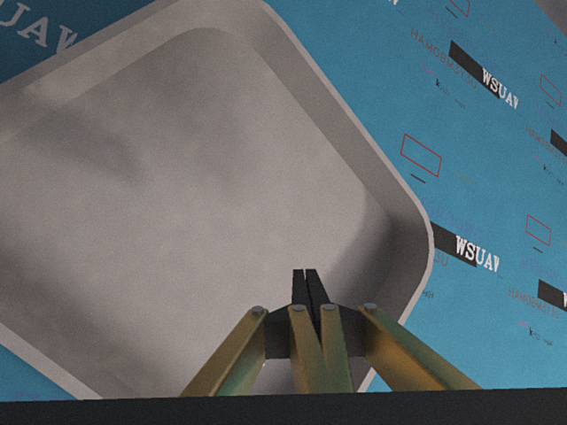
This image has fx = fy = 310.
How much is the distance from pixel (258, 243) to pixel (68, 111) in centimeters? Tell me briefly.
~13.8 cm

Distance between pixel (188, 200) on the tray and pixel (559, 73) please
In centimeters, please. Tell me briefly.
About 56.9 cm.

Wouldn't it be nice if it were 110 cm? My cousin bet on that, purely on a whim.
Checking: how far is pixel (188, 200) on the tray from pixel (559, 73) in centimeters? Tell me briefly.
About 56.9 cm.

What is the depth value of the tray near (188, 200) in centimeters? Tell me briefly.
About 19.9 cm.

